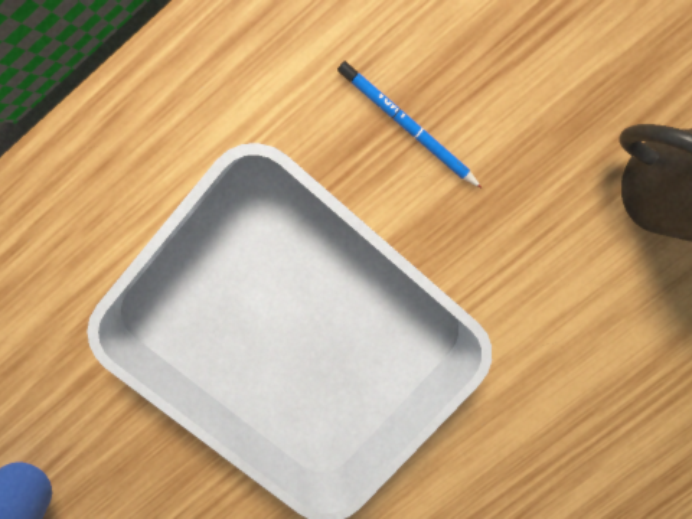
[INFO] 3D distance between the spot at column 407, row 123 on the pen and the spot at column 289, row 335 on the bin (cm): 16.5
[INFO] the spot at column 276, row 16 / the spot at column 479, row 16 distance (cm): 13.1
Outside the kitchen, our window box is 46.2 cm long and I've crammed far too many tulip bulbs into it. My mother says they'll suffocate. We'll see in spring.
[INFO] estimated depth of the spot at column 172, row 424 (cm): 40.1
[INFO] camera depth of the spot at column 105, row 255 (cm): 37.2
